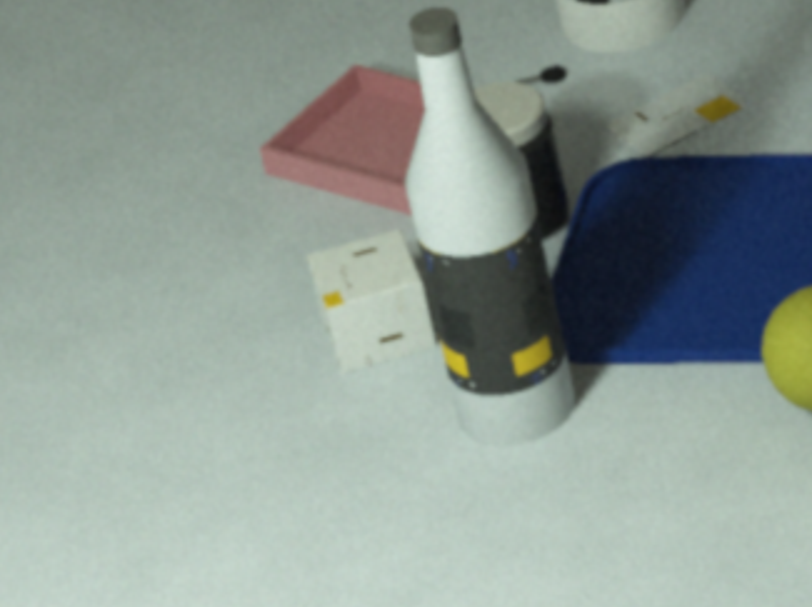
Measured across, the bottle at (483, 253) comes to 0.07 m.
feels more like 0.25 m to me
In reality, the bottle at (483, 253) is 0.07 m wide.
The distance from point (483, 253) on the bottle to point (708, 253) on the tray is 0.26 m.
